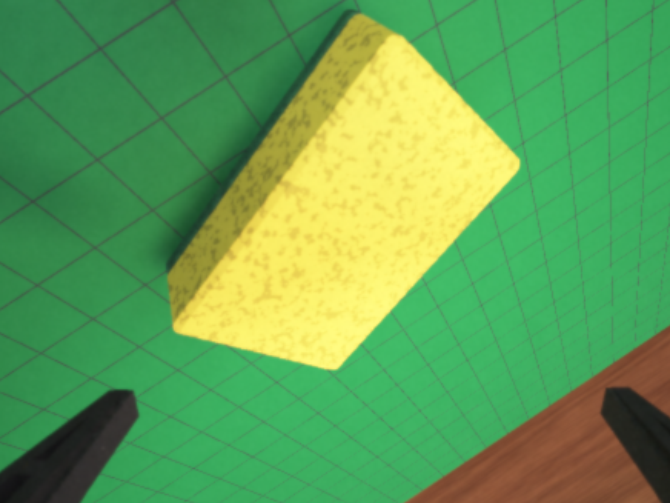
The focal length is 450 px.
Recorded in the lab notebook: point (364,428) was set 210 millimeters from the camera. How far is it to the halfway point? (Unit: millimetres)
105 mm.
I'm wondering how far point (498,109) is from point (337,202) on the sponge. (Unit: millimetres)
Approx. 64 mm.
